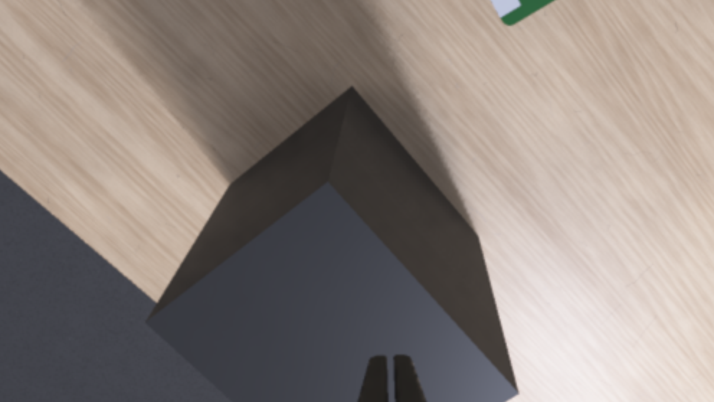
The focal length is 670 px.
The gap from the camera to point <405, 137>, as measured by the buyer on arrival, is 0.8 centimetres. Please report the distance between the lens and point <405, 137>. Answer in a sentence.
About 25.8 centimetres, going by the photo. Is 0.8 centimetres a typo?
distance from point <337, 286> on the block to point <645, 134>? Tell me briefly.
I get 14.8 centimetres.
